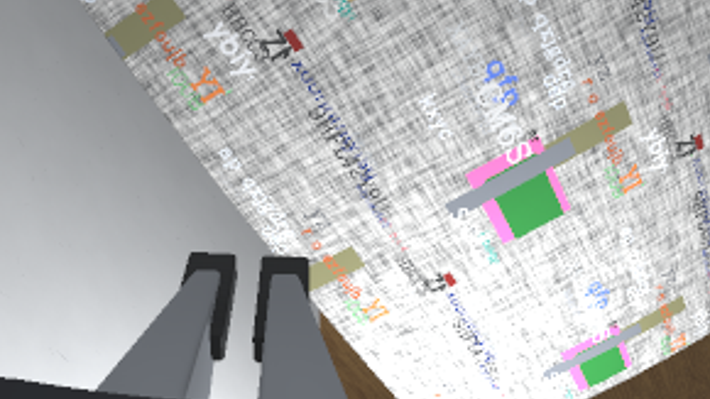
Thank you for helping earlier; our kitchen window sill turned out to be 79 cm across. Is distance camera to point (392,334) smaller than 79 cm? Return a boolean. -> true
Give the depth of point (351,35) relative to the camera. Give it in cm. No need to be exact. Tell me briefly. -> The camera is 42 cm from point (351,35).
